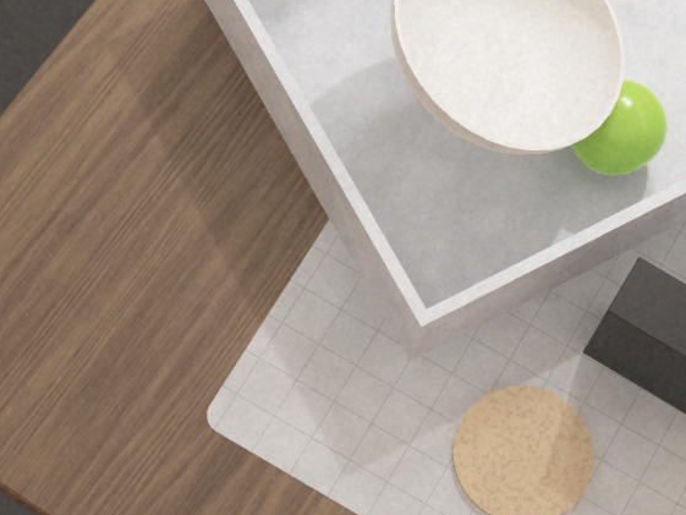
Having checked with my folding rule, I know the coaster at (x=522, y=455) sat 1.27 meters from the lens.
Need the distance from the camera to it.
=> 1.27 meters
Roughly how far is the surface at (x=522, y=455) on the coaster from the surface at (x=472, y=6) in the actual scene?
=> approx. 0.3 meters
